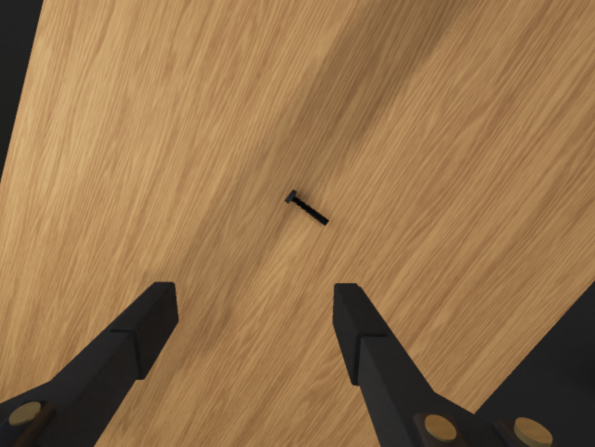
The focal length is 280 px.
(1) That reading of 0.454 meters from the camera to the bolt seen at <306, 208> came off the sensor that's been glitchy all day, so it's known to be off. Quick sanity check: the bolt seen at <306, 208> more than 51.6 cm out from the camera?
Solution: Nope
